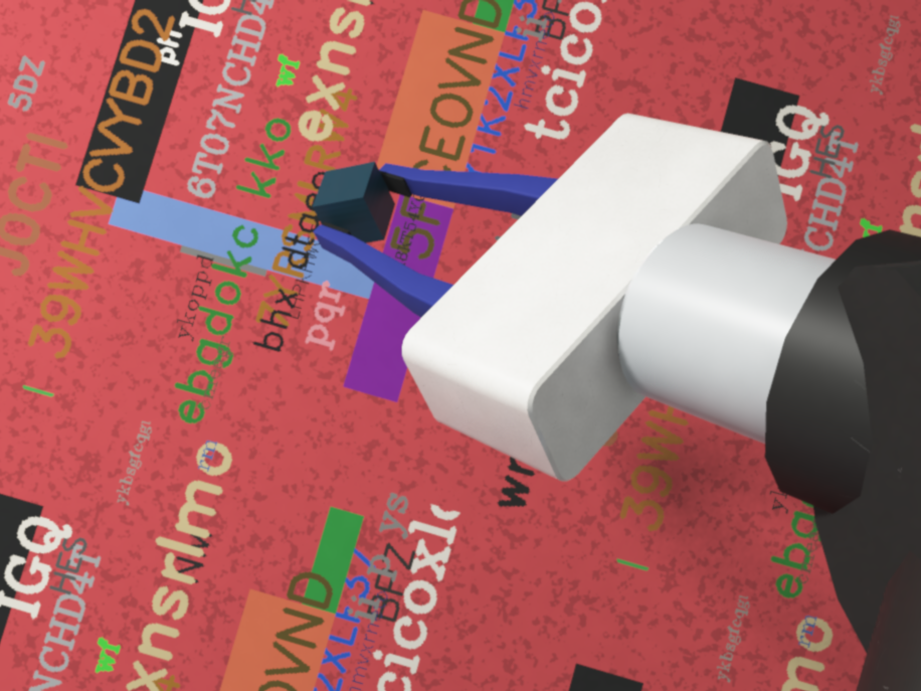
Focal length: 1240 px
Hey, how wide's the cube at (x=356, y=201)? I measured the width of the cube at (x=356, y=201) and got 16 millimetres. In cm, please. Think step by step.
Actual size = 1.6 cm (from the question)
Answer: 1.6 cm
